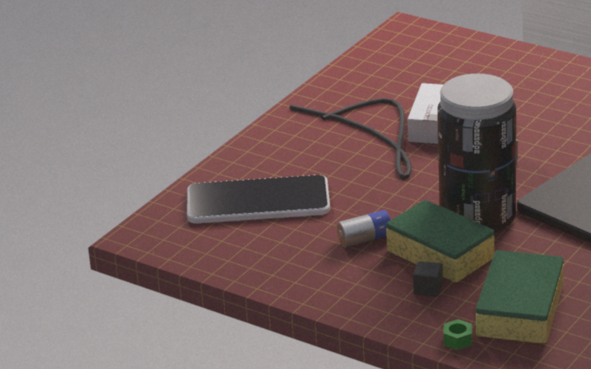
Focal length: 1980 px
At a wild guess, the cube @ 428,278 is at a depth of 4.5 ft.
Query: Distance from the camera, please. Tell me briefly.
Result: The camera is separated from the cube @ 428,278 by 6.1 ft.
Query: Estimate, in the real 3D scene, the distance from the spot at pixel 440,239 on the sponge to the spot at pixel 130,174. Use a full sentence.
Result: The Euclidean distance from the spot at pixel 440,239 on the sponge to the spot at pixel 130,174 measures 6.7 ft.
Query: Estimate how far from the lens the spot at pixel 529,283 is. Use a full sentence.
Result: The distance between the lens and the spot at pixel 529,283 is 6 ft.
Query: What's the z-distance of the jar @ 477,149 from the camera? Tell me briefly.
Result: The jar @ 477,149 sits 6.3 ft from the camera.
